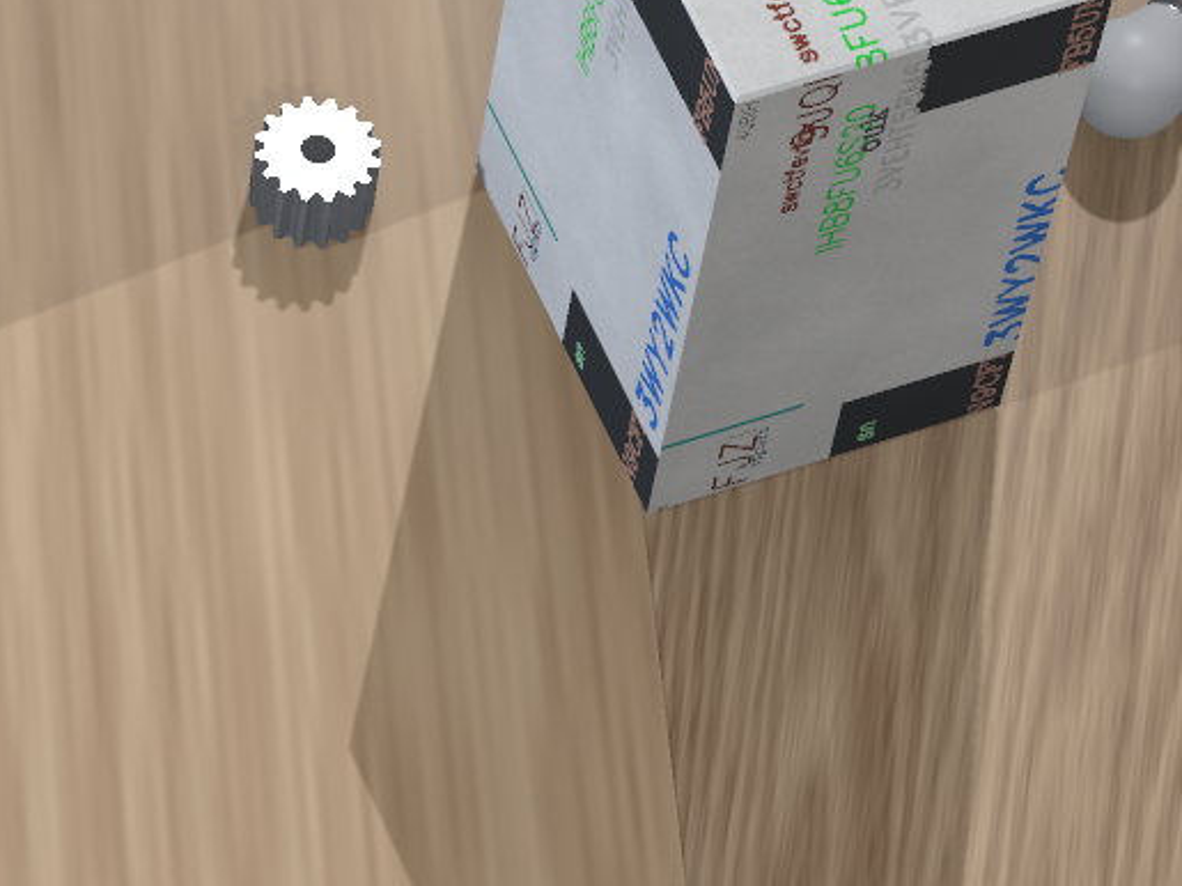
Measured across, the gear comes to 0.02 meters.
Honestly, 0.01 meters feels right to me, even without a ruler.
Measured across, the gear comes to 0.02 meters.
